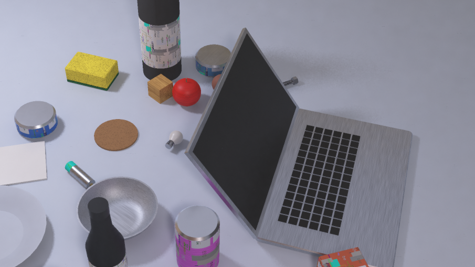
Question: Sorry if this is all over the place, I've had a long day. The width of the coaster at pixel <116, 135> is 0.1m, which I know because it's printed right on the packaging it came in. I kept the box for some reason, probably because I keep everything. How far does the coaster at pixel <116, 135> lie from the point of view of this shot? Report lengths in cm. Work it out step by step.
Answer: True span = 10.0 cm (given)
Endpoints: (94, 135), (137, 135)
Apparent span = 137 - 94 = 43 px
Focal length ≈ 680 px
Depth = focal length * true span / apparent span = 680 * 10.0 / 43 = 158.1 cm
